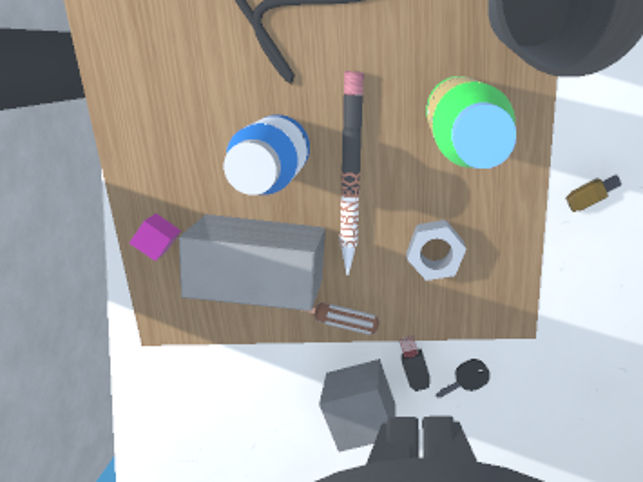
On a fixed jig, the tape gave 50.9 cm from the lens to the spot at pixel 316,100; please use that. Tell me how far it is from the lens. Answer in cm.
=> 50.9 cm.
